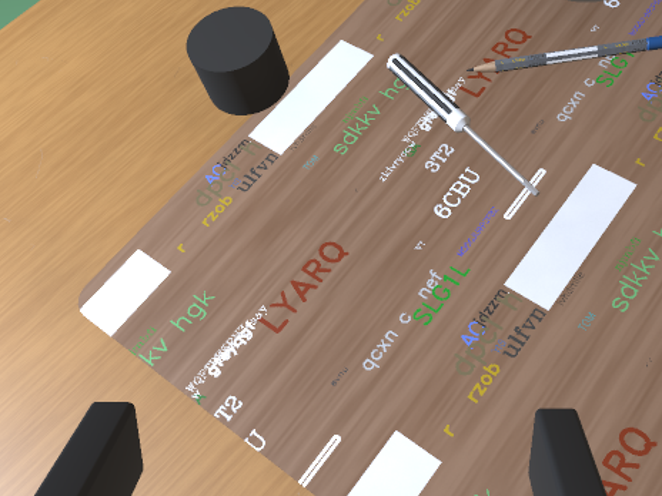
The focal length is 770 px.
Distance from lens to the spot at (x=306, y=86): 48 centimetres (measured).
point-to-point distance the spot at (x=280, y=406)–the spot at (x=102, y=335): 11 centimetres.
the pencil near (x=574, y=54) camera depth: 44.2 centimetres.
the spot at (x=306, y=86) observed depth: 48 centimetres.
